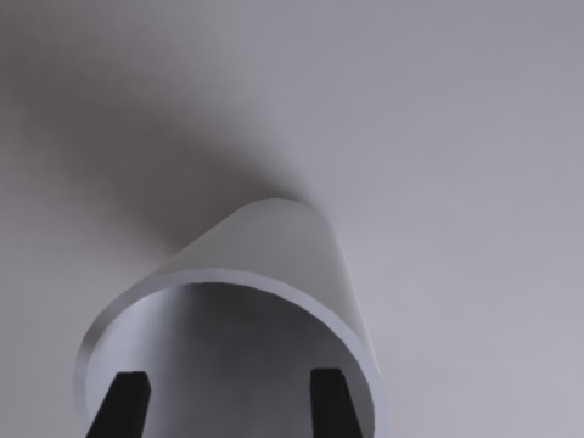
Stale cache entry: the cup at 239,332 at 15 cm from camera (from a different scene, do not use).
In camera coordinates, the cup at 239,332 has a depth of 19 cm.
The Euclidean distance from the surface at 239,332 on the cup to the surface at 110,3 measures 12 cm.
